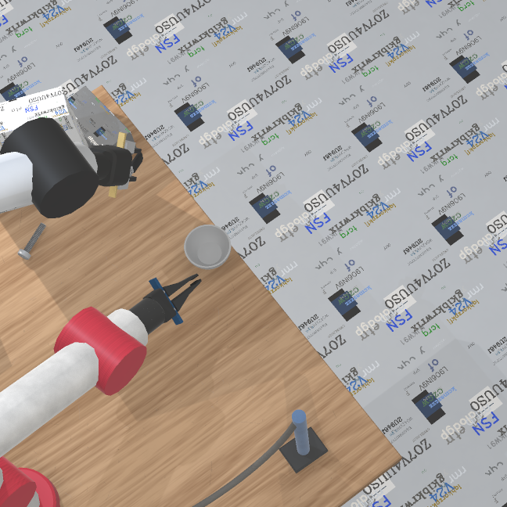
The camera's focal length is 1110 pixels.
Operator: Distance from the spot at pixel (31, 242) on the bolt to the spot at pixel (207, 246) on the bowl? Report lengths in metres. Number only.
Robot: 0.32
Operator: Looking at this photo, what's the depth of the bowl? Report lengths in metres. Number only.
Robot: 2.03
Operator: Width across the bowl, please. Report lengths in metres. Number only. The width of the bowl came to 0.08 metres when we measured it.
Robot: 0.08
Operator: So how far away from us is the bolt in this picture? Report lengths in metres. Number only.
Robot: 1.94
